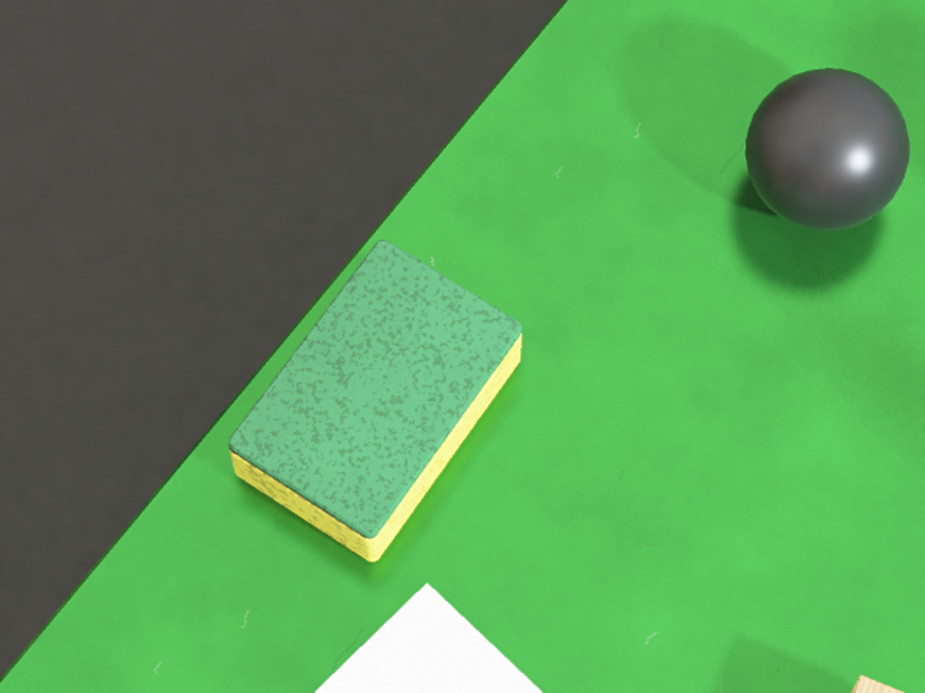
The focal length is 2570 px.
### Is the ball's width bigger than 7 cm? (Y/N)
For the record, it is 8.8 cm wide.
Y.

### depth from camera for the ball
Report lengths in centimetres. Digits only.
137.8

